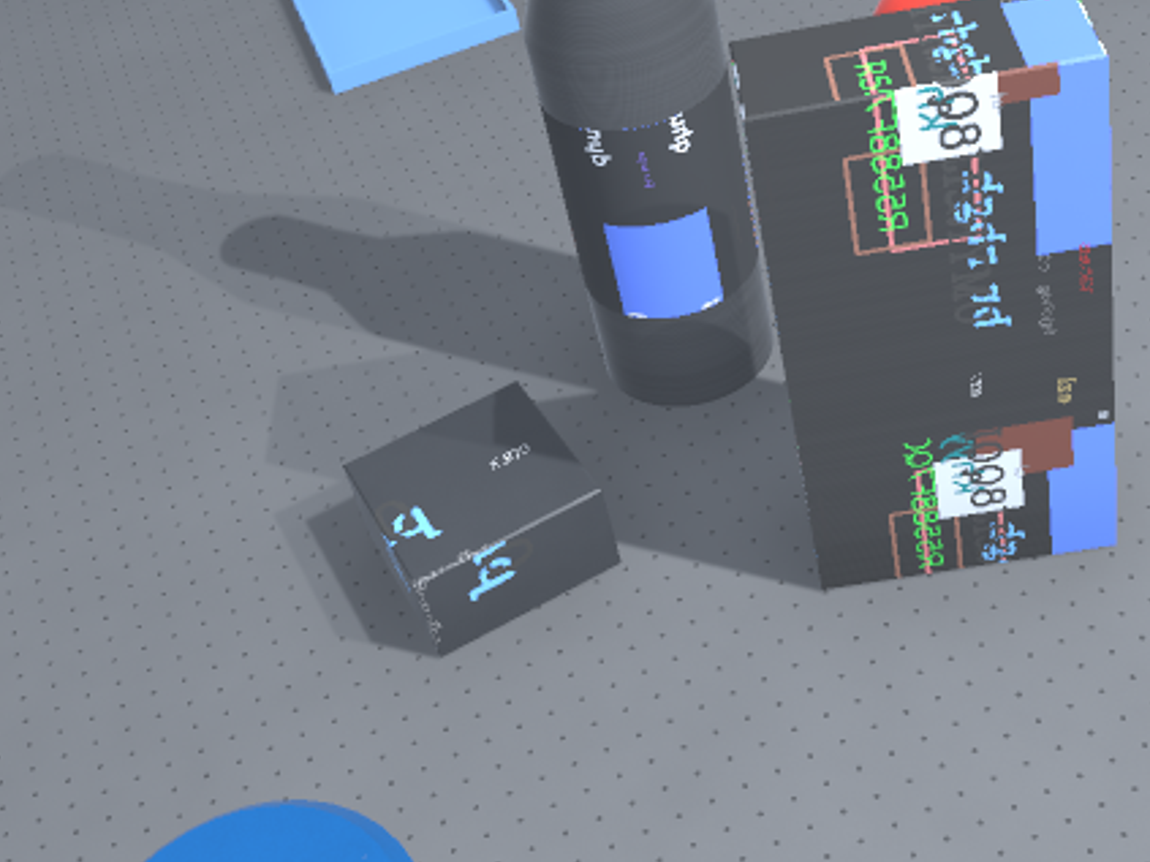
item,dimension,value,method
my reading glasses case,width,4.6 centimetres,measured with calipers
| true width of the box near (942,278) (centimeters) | 8.6 |
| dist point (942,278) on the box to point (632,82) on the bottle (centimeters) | 11.7 |
